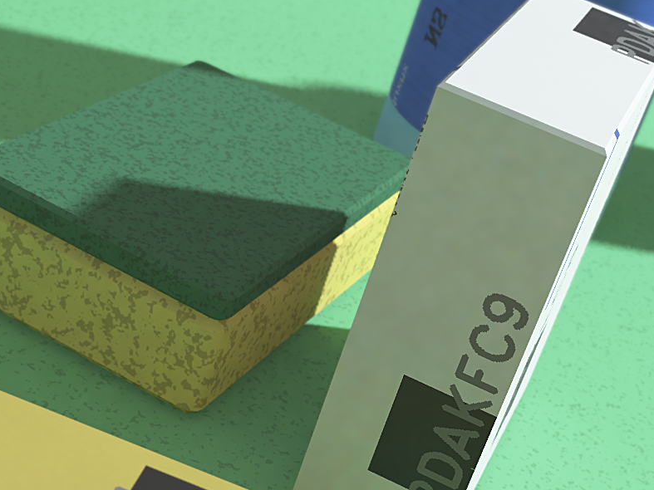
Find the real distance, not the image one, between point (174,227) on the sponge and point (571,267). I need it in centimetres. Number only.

7.3

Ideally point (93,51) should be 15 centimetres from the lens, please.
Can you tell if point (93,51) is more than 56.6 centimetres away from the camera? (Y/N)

N

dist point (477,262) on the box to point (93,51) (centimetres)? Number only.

20.7

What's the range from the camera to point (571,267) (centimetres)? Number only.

28

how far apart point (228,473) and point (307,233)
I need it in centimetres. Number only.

5.3

